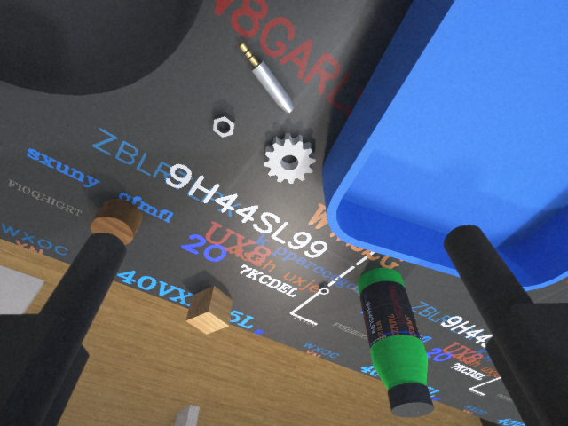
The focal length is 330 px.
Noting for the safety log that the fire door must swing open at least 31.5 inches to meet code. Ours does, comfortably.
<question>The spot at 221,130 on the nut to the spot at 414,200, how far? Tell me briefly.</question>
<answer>About 6 inches apart.</answer>
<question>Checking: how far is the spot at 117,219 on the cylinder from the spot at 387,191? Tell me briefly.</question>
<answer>It's about 8 inches.</answer>
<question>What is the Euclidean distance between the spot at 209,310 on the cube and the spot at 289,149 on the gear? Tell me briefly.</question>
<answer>Around 7 inches, point to point.</answer>
